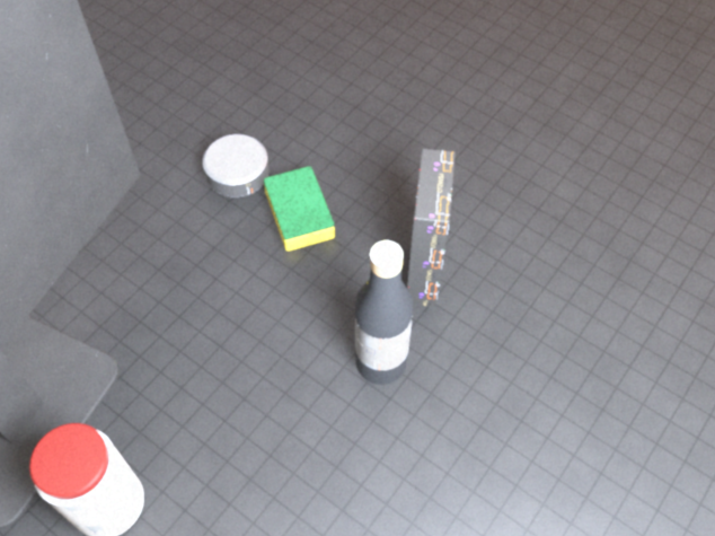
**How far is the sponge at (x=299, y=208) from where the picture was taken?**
Roughly 41 in from the viewpoint.

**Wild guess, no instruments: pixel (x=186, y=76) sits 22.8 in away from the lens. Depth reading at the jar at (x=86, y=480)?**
It's 29.1 in away.

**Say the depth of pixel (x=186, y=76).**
Roughly 47.5 in from the viewpoint.

